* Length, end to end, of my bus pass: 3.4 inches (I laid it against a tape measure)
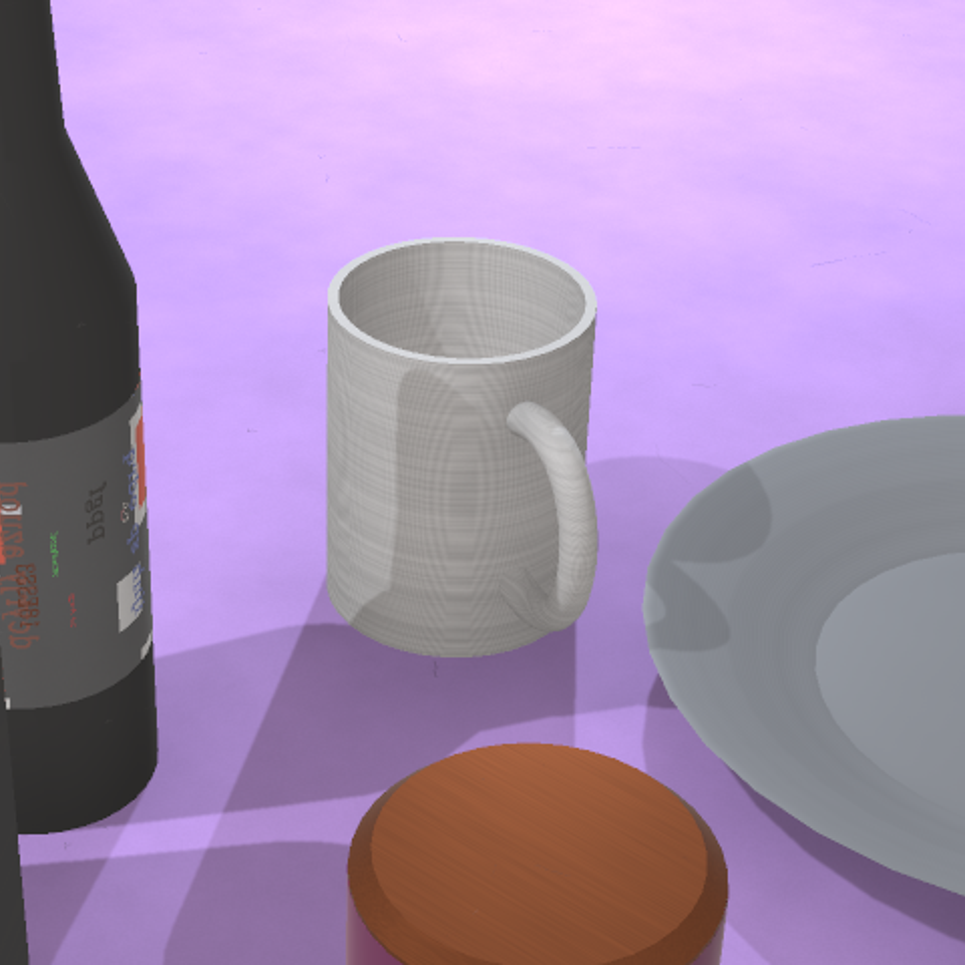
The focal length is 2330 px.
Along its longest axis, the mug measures 5 inches.
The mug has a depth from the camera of 24 inches.
